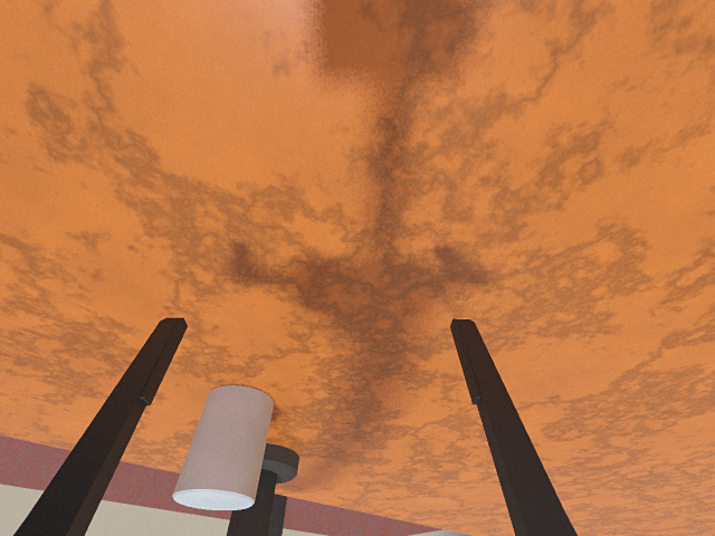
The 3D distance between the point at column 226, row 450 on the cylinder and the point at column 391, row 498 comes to 41.8 cm.
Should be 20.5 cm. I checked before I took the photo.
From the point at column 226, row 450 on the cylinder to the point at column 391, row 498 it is 20.5 cm.
